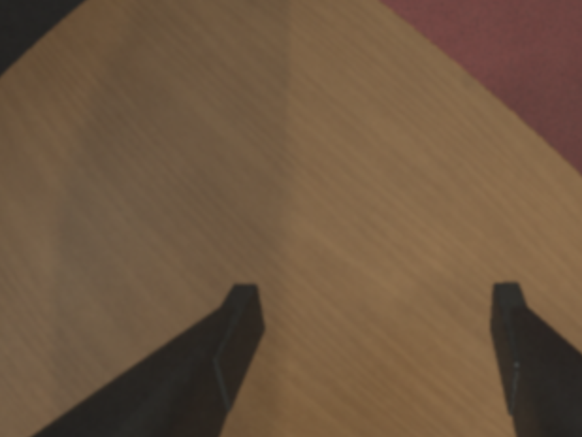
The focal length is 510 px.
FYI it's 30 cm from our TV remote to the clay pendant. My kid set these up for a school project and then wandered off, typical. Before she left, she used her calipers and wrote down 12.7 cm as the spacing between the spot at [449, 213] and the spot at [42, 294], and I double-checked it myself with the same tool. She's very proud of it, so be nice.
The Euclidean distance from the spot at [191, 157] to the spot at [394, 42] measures 7.7 cm.
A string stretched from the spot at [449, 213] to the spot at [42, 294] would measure 12.7 cm.
